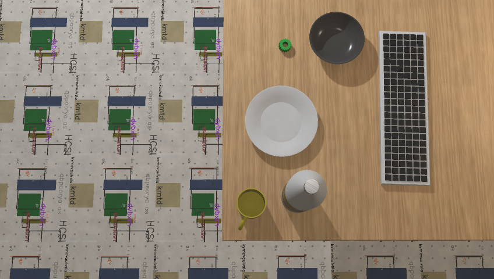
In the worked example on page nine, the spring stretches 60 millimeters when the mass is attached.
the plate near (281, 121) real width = 196 millimeters.
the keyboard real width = 130 millimeters.
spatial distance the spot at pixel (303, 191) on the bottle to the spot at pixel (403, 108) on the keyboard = 477 millimeters.
